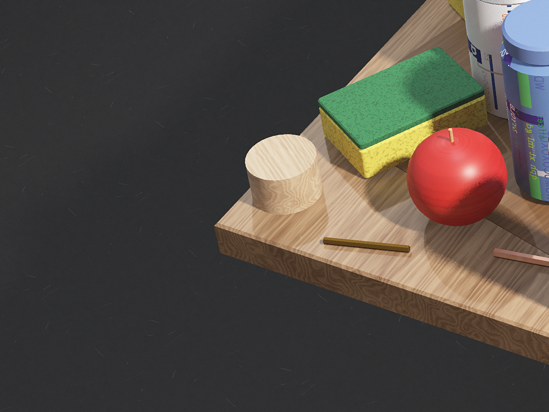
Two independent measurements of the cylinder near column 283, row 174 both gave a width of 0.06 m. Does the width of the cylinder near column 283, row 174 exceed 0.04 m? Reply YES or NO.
YES.
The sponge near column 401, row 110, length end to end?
~0.13 m.
